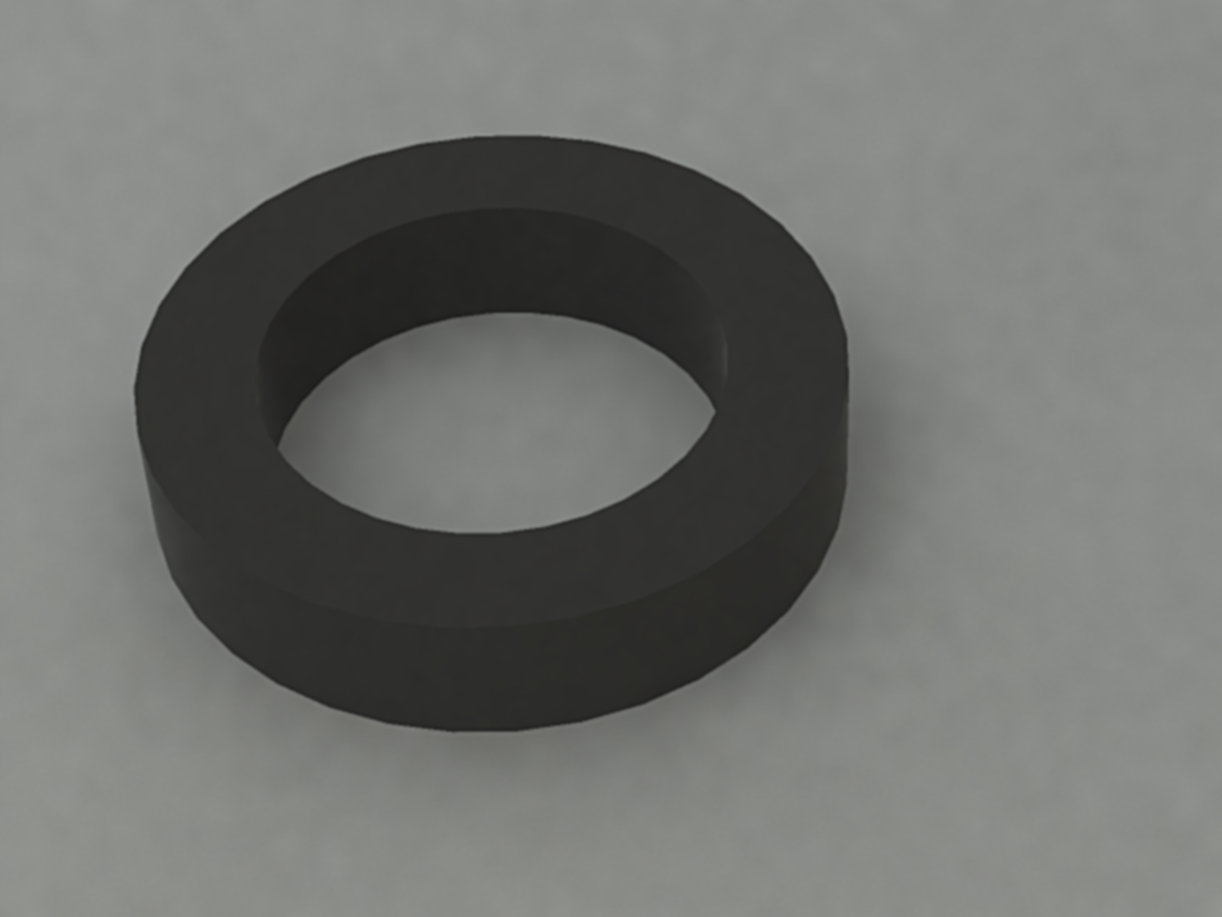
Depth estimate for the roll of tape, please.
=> 48 cm
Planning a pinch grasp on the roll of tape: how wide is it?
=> 11.2 cm
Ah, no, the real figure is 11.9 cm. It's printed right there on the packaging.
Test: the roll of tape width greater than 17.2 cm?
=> no
